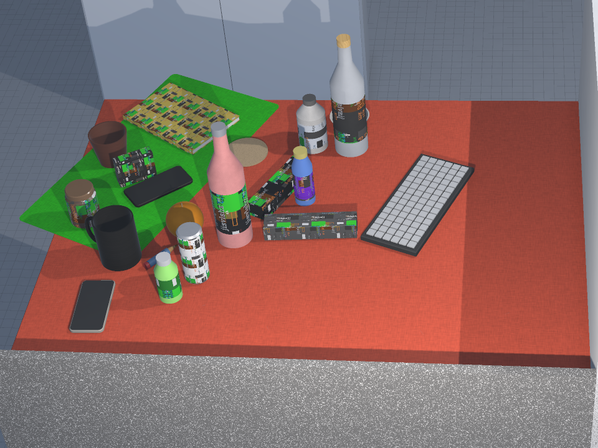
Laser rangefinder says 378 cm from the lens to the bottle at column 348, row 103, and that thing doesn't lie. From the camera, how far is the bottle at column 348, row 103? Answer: 378 cm.
